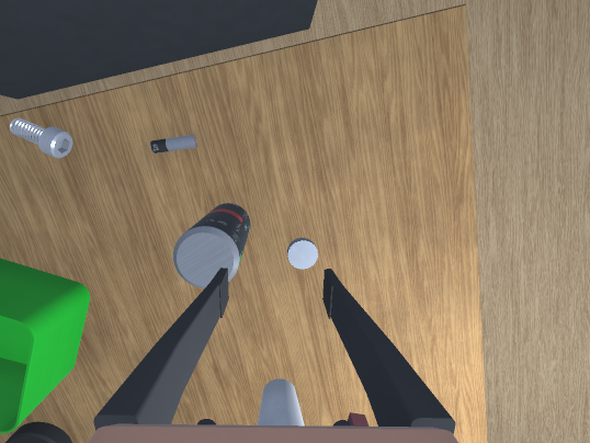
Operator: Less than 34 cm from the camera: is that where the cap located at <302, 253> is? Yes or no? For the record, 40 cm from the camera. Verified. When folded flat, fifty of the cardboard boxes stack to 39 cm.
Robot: no
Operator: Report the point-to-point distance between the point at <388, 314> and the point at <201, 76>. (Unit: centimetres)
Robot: 44 cm
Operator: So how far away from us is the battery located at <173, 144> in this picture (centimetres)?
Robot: 35 cm
